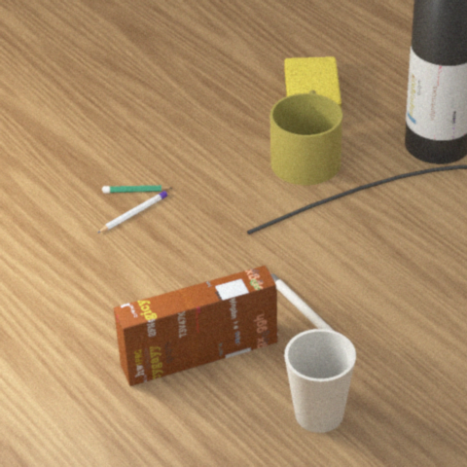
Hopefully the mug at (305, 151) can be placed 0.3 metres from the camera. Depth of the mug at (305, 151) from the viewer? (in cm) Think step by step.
True span ≈ 8.8 cm
Opposite edges: (270, 137), (341, 137)
Apparent span = 341 − 270 = 71 px
Focal length ≈ 1400 px
Depth = focal length × true span / apparent span = 1400 × 8.8 / 71 = 173.5 cm
